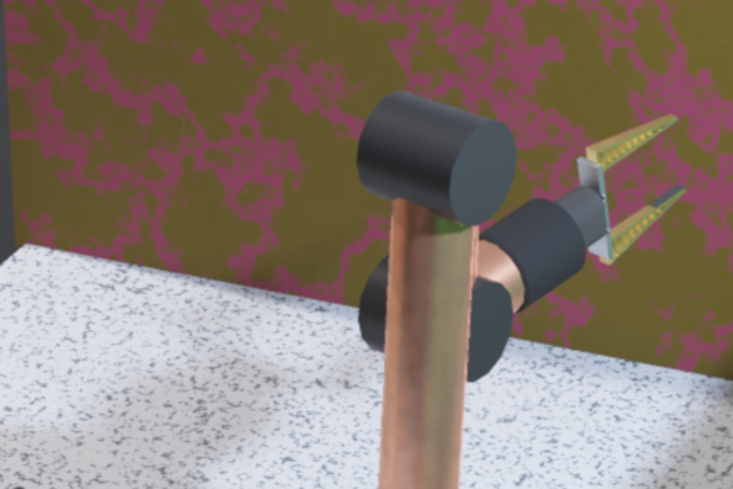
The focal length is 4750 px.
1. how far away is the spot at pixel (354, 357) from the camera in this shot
The scene depth at the spot at pixel (354, 357) is 4.4m.
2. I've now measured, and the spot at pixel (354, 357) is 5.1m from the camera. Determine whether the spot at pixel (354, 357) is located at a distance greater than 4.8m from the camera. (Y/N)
Y
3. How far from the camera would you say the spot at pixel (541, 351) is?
Relative to the camera, the spot at pixel (541, 351) sits at a depth of 5.1m.
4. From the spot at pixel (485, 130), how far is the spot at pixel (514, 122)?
In the real scene, the spot at pixel (485, 130) and the spot at pixel (514, 122) are separated by 0.7m, point to point.
